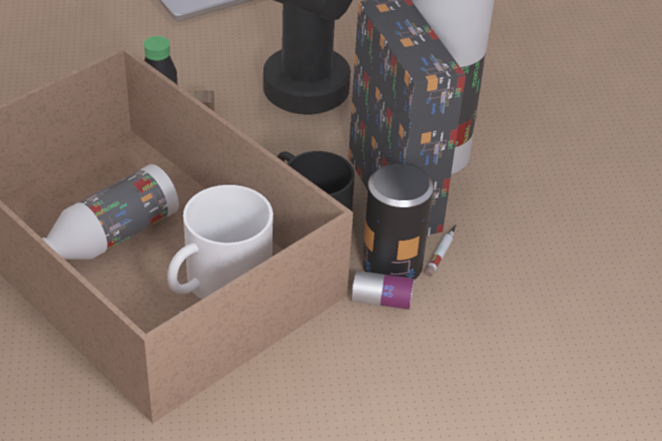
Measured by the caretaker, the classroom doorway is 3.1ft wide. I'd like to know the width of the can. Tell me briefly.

Probably around 0.2ft.

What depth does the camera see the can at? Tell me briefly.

Around 4.1ft.

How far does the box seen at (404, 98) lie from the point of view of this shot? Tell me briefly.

Depth: 4.1ft.

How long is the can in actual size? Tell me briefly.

About 0.4ft.

